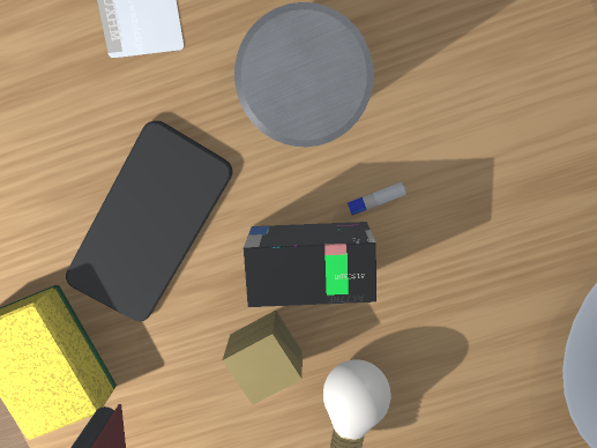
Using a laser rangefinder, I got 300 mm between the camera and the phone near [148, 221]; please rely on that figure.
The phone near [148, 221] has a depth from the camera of 300 mm.
